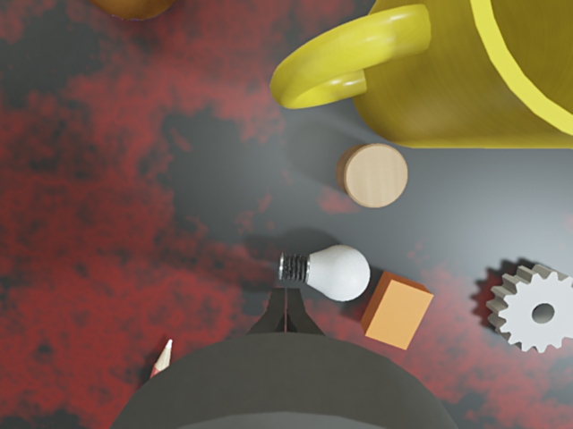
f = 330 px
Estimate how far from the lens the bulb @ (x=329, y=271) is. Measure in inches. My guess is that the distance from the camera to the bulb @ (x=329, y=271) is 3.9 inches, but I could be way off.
about 6 inches
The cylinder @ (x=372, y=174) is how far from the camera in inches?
about 5.5 inches
